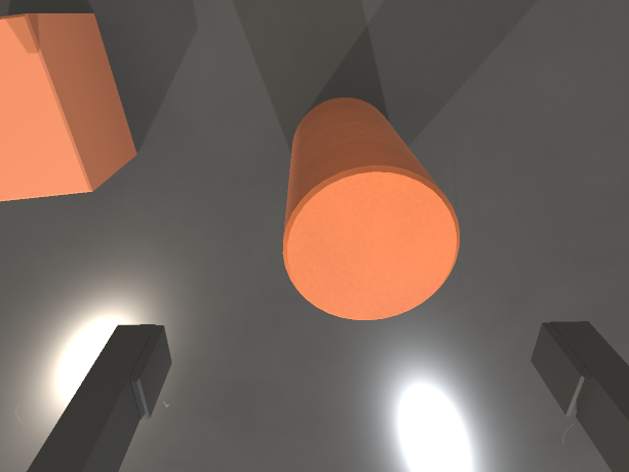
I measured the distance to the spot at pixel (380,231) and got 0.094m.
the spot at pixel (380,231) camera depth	0.094m
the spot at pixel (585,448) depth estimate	0.259m
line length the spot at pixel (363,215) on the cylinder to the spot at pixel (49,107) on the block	0.096m
